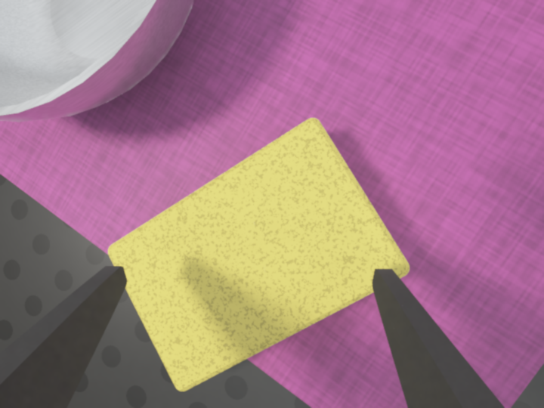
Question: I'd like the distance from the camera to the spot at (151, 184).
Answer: 15.9 cm.

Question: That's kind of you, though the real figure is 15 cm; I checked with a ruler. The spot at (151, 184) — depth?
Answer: 15 cm.

